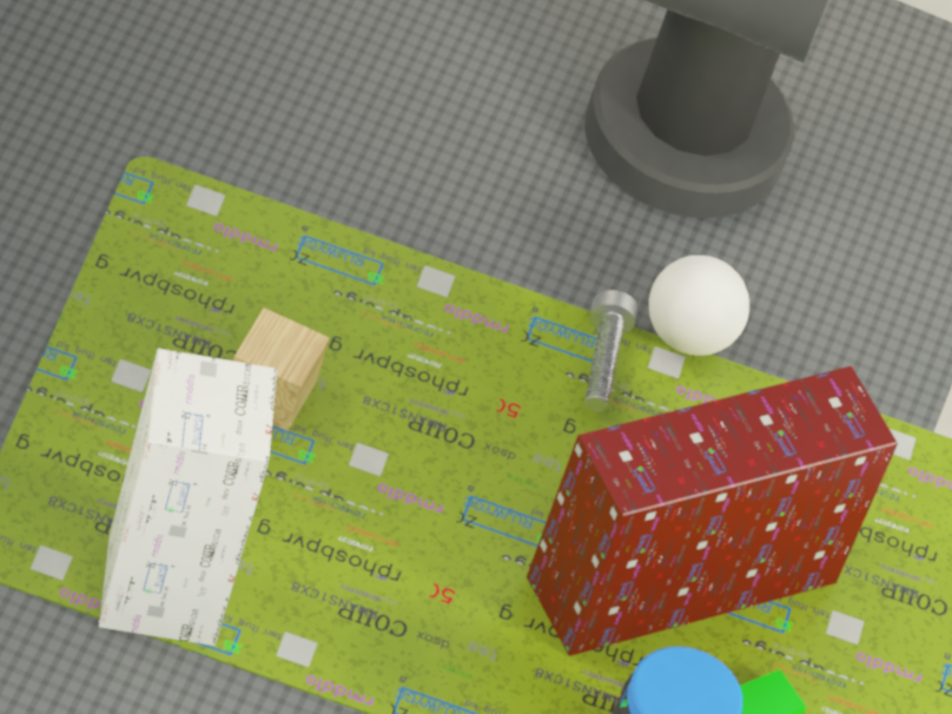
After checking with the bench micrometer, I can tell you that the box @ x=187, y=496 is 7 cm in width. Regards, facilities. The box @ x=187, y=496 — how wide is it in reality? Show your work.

Physical size = 7.0 cm (your figure)
So the width is 7.0 cm.
